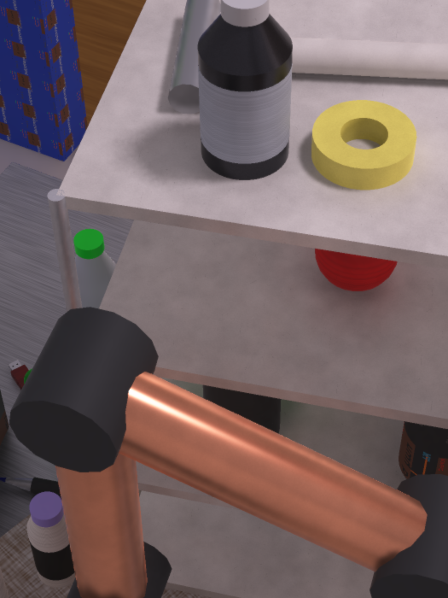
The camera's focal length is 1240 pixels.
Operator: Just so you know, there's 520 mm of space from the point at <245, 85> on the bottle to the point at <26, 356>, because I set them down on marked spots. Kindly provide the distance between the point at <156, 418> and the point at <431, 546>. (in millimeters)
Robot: 149 mm
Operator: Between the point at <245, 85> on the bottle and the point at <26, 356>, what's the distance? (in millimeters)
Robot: 520 mm
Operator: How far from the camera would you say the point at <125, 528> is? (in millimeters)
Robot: 680 mm
